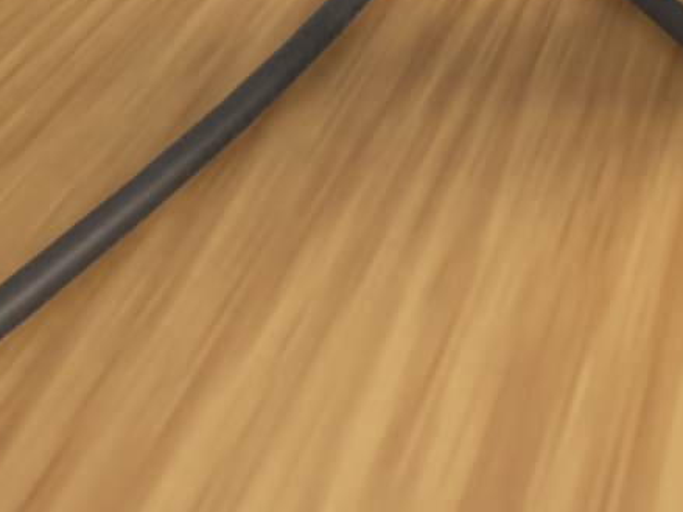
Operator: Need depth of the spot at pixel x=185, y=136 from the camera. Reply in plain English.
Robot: Estimated at 10.5 inches.
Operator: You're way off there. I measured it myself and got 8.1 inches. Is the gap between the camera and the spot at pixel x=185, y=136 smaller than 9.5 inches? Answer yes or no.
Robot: Yes
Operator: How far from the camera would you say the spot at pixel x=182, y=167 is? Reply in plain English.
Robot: It's 7.9 inches away.
